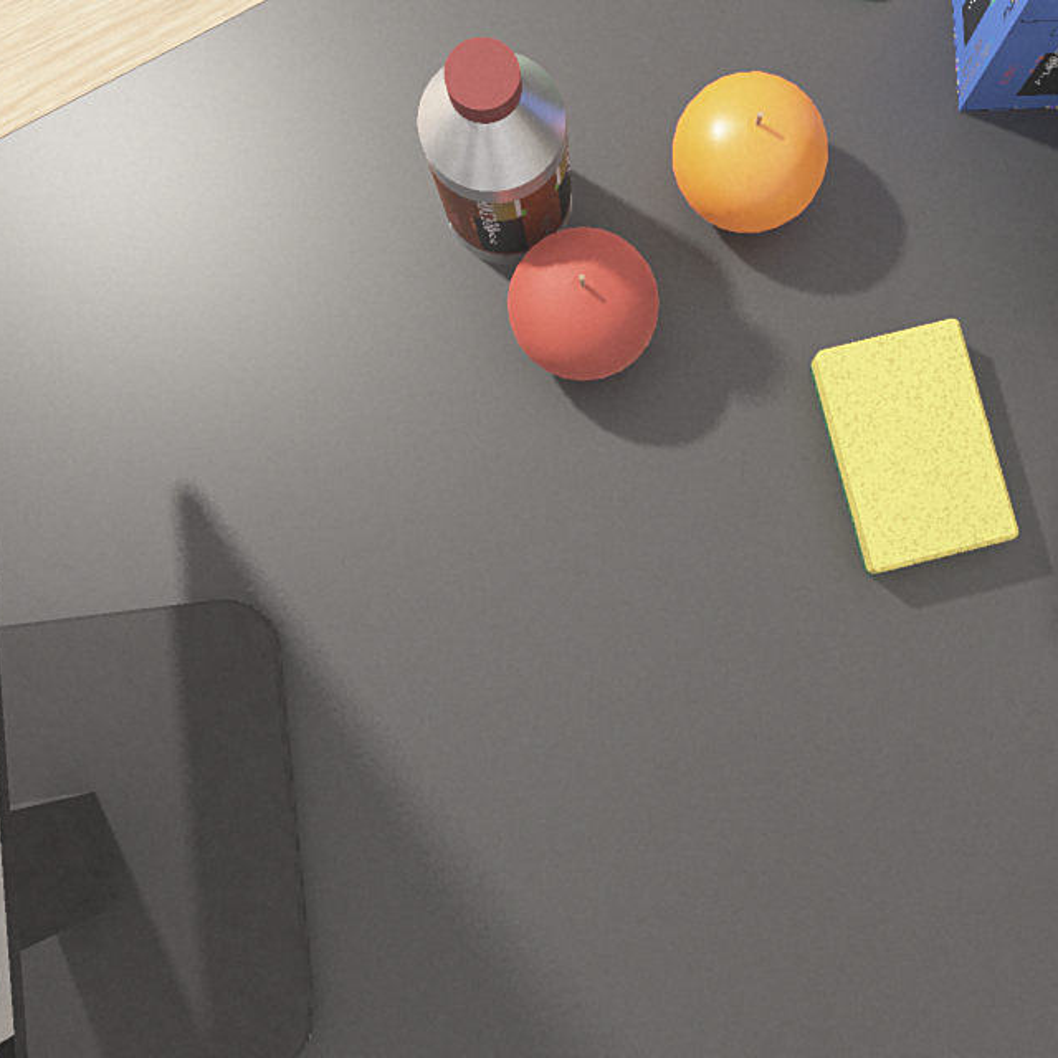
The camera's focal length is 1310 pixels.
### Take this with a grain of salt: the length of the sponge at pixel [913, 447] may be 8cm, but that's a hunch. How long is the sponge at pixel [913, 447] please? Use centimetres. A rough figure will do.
About 11cm

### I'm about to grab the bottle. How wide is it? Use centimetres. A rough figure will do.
About 6cm

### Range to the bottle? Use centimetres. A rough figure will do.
About 53cm

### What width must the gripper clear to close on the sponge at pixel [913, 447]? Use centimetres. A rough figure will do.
About 7cm

